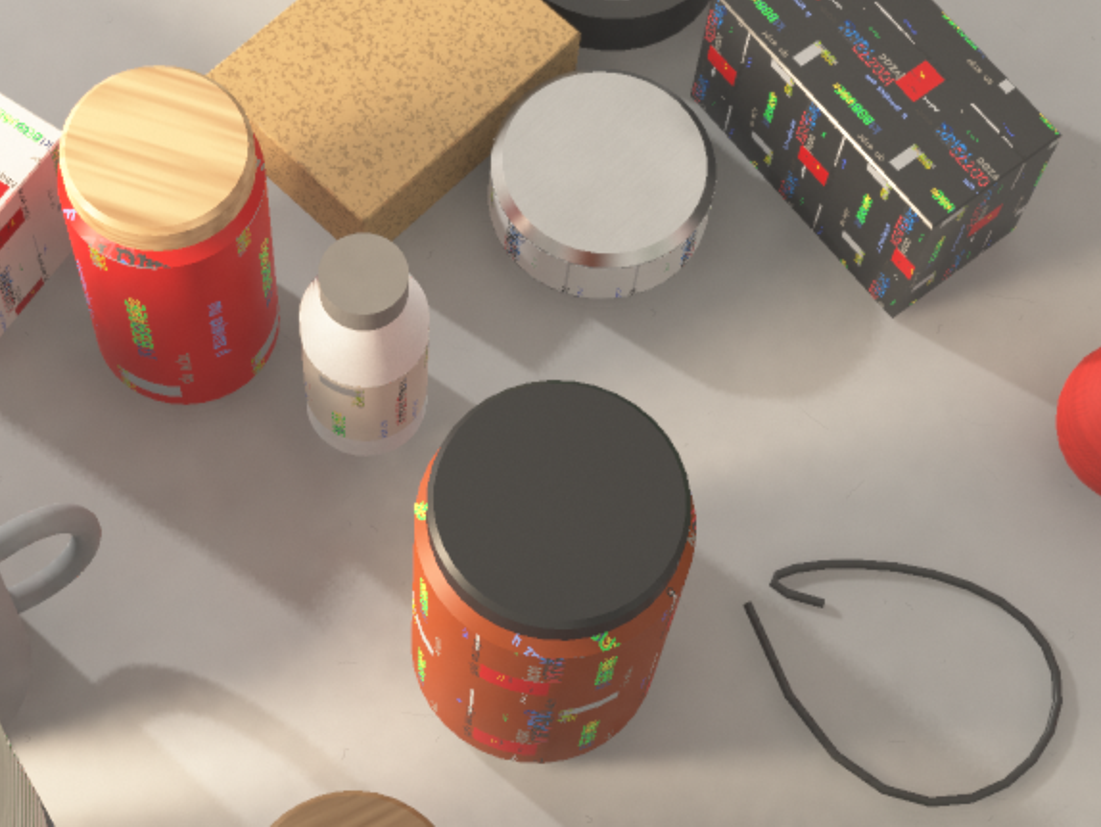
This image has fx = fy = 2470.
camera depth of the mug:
797mm.
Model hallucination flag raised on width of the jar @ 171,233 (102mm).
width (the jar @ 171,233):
65mm.
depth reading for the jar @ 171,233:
784mm.
